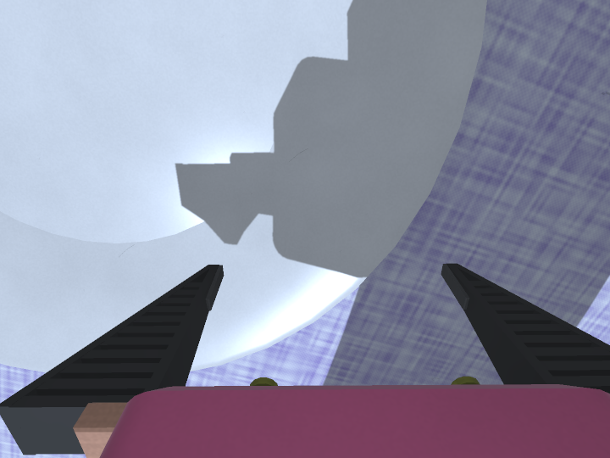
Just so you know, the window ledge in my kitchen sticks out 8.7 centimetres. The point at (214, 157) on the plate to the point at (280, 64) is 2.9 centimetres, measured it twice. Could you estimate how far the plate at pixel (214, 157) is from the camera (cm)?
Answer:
about 9.4 centimetres
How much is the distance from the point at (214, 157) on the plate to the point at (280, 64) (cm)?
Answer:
2.9 centimetres
